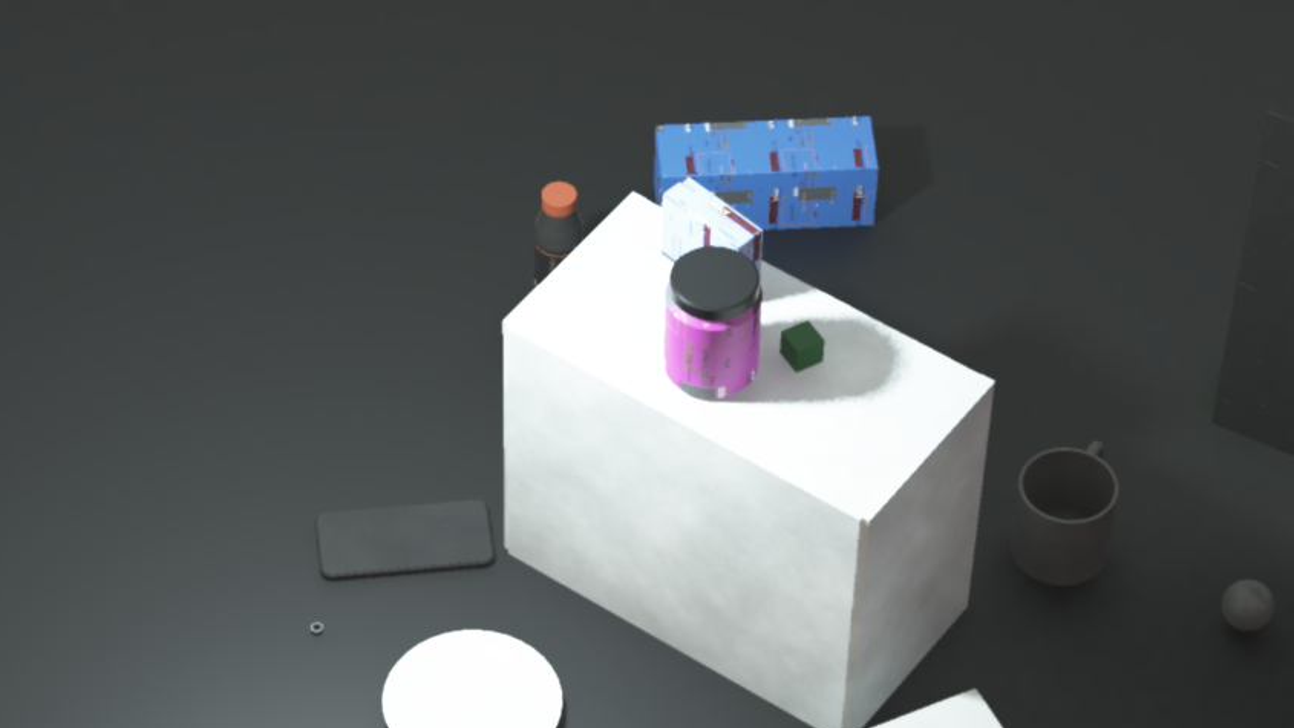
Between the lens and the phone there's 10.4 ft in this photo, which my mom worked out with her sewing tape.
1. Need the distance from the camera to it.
10.4 ft
